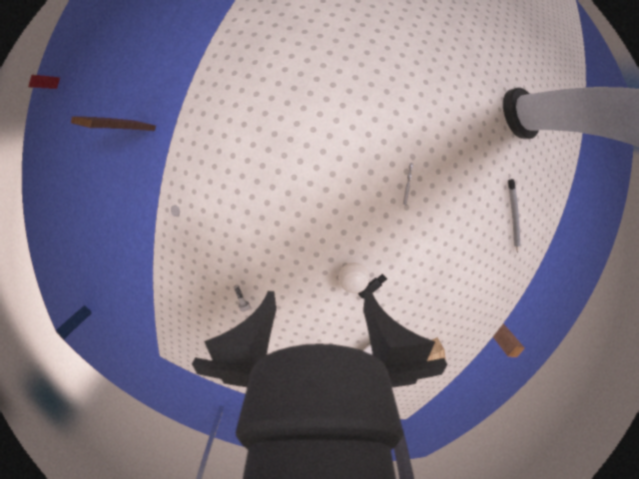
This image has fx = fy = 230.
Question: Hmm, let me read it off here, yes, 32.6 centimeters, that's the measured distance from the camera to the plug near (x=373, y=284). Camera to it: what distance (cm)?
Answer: 32.6 centimeters

